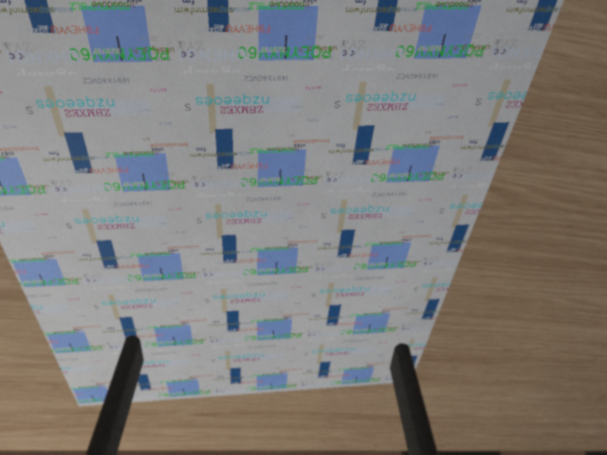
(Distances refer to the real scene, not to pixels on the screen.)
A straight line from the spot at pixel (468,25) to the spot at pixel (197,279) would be 15.6 centimeters long.
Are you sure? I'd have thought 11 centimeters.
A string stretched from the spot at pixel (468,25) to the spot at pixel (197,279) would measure 15.6 centimeters.
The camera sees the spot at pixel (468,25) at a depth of 17 centimeters.
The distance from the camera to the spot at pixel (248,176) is 20 centimeters.
